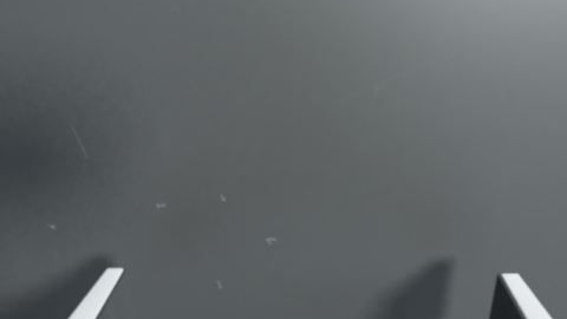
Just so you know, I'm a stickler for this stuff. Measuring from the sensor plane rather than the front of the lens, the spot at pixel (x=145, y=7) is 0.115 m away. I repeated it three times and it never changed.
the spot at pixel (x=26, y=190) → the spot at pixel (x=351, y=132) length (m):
0.083
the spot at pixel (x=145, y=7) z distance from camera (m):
0.115
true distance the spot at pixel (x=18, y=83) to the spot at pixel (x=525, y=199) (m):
0.125
